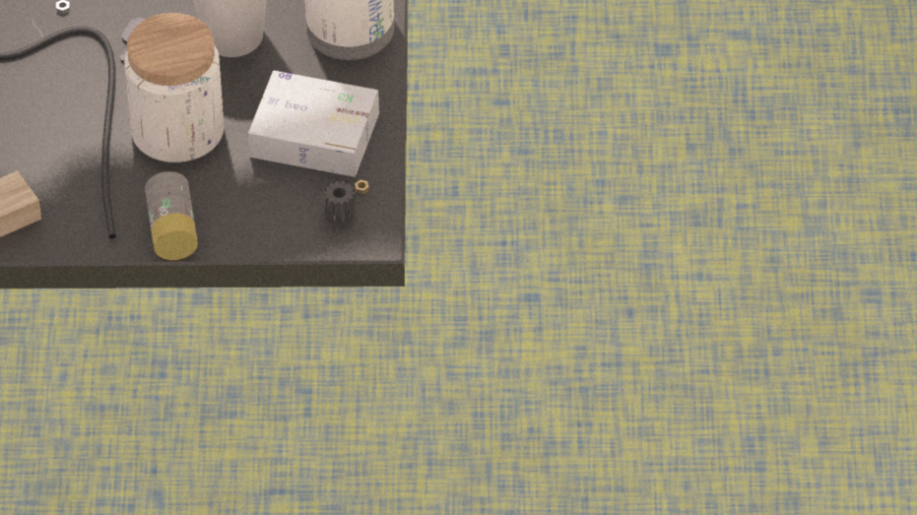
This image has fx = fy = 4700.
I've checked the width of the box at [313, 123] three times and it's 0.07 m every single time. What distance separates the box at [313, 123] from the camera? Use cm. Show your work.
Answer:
True size = 7.0 cm (as stated)
Edge pixels: (256, 112), (370, 134)
Size in pixels = sqrt((370 - 256)^2 + (134 - 112)^2) = 116 px
Distance from the camera = focal length * true size / size in pixels = 4700 * 7.0 / 116 = 283.6 cm
